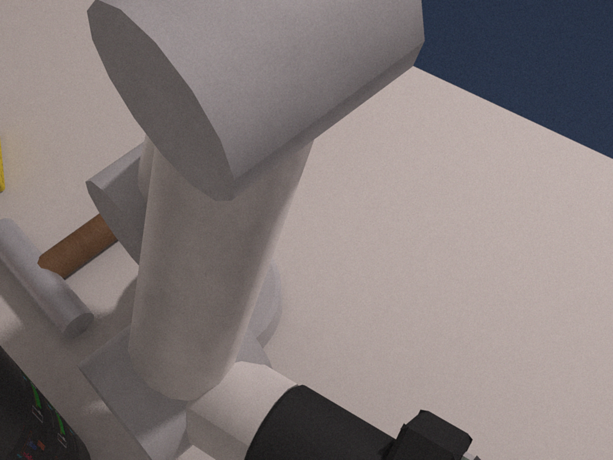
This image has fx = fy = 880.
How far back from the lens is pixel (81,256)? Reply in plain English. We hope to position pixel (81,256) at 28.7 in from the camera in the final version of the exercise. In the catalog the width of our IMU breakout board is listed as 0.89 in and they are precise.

Somewhere near 26.6 in.

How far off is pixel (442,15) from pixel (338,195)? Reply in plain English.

roughly 50.2 in

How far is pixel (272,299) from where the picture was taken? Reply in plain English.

Close to 25.1 in.

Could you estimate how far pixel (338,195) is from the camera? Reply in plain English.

Approximately 28.4 in.

